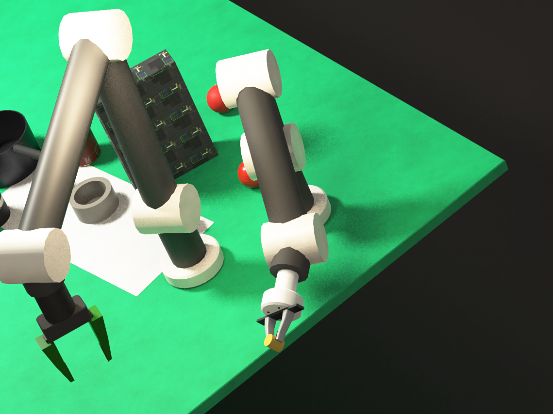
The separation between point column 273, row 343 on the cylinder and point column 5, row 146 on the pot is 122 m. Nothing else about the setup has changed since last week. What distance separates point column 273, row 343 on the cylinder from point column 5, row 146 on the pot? That 122 m doesn't fit this picture. I'd estimate 122 cm.
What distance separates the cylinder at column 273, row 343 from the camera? around 442 cm
